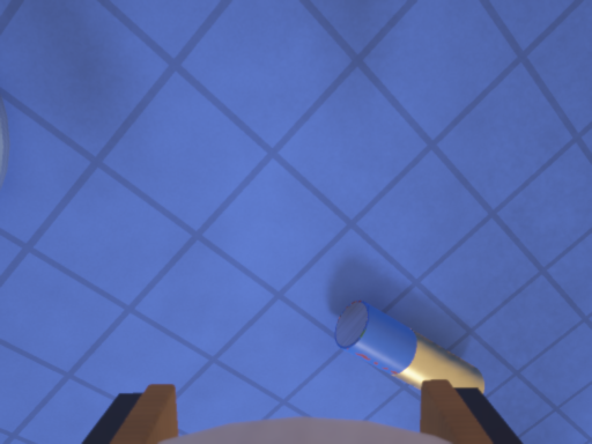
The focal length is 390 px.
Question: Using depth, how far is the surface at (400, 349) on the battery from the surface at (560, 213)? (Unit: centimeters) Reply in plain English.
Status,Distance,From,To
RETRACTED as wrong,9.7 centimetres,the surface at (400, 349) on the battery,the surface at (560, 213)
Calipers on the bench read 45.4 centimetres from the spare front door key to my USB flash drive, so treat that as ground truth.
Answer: Between the surface at (400, 349) on the battery and the surface at (560, 213), the distance is 8.9 centimetres.

